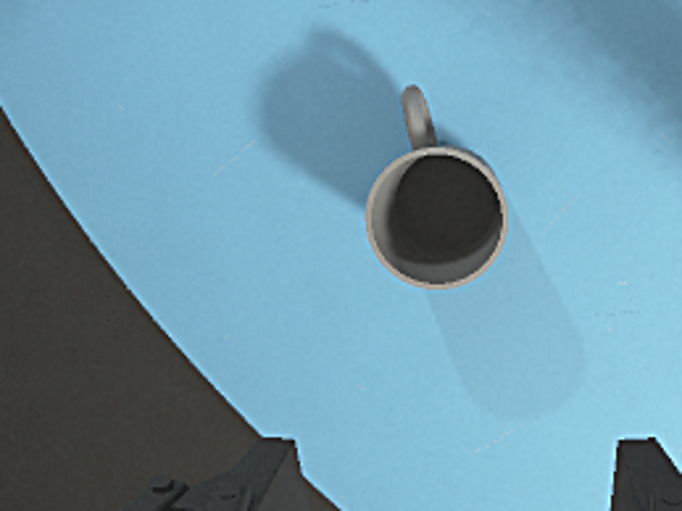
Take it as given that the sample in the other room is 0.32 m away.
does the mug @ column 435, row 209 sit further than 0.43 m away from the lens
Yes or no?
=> no
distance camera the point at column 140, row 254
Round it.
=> 0.43 m
